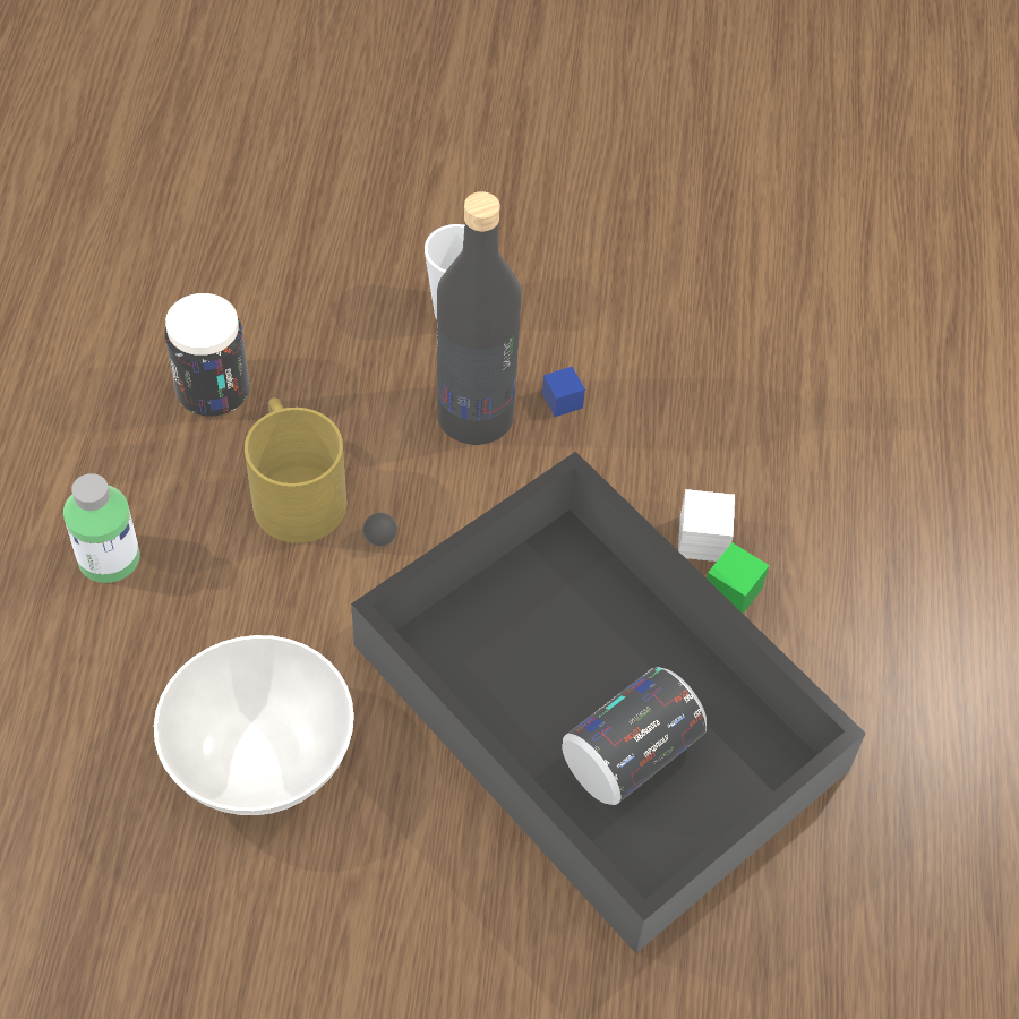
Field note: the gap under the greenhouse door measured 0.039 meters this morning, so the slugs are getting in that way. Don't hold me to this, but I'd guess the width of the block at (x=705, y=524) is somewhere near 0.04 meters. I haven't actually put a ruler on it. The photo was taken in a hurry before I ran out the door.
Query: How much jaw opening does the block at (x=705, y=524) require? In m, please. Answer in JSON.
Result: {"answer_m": 0.05}
